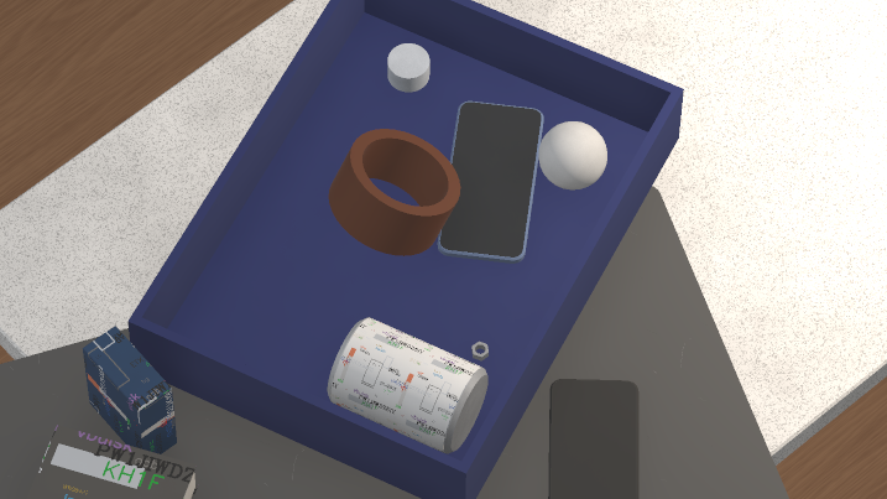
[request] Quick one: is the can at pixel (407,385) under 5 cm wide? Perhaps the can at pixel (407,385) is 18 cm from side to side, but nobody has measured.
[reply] No.
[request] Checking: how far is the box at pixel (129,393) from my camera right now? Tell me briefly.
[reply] Maybe 326 cm.
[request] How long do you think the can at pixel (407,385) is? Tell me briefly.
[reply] Around 12 cm long.
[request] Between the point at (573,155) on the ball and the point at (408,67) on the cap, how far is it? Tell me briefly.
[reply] Looks like 17 cm.
